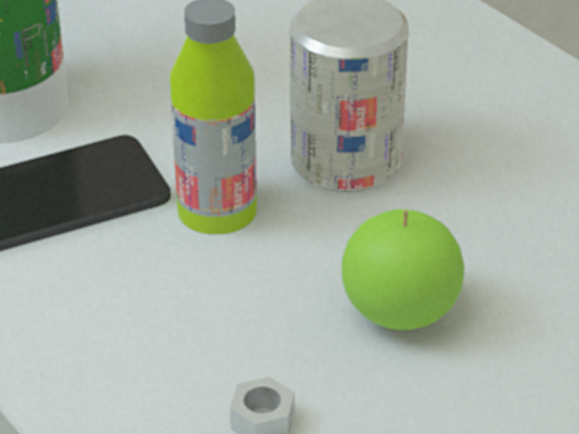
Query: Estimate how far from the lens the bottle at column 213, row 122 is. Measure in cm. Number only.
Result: 95.3
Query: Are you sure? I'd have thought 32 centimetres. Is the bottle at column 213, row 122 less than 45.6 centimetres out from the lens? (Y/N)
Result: N
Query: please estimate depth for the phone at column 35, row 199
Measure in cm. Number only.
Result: 102.3
